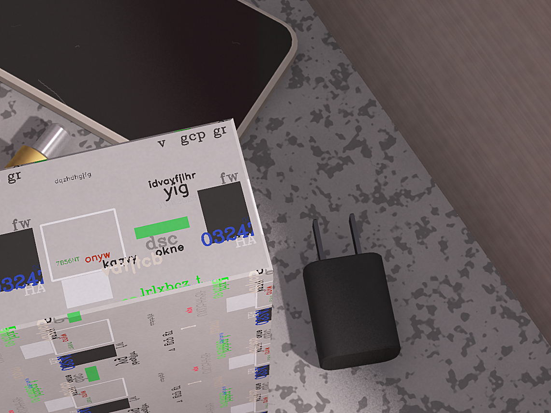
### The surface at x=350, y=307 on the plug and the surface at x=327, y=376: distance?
26 millimeters

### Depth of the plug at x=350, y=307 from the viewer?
544 millimeters

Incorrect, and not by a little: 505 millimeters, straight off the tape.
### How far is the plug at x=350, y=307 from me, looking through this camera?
505 millimeters

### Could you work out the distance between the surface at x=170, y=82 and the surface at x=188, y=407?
135 millimeters

